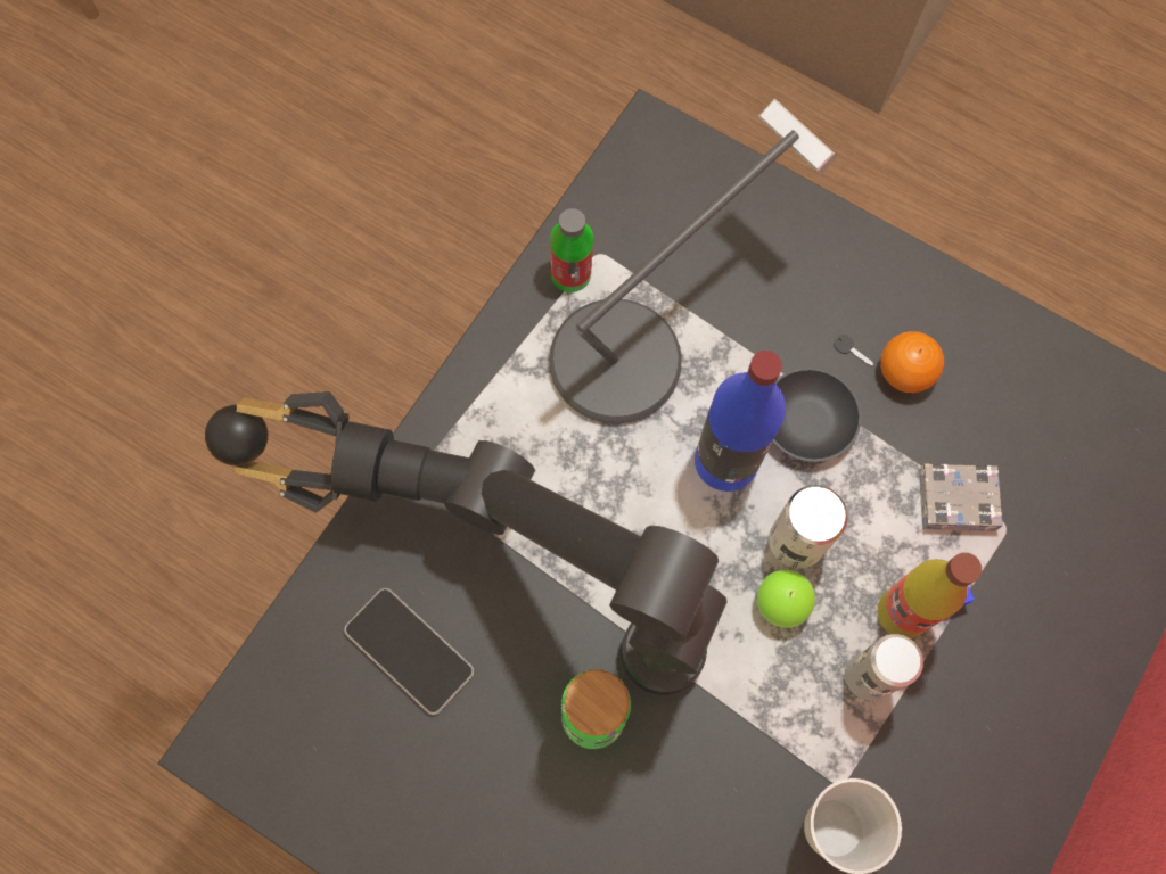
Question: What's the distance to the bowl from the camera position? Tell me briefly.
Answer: That's 1.49 m.

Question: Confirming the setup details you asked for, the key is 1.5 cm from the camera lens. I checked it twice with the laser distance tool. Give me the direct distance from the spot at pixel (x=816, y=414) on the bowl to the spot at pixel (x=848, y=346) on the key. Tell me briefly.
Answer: Around 0.1 m, point to point.

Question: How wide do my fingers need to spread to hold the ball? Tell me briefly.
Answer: I'd put it at 0.06 m.

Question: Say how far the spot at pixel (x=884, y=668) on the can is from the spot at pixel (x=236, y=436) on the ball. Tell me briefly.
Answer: Around 0.71 m, point to point.

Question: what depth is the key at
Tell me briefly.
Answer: Roughly 1.52 m. The 1.5 cm figure must have the wrong number or unit.

